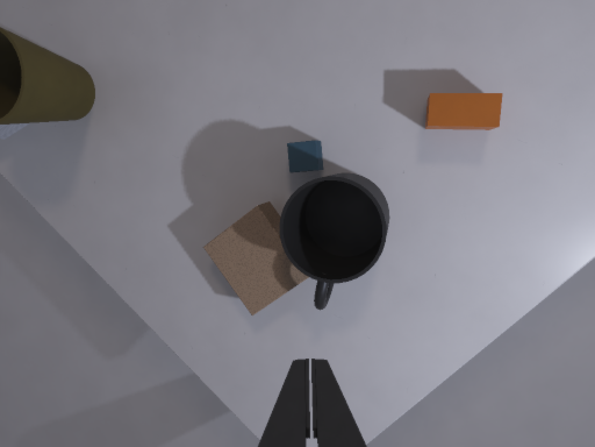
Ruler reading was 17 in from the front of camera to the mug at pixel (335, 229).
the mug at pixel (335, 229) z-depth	17 in
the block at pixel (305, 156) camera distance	15.9 in
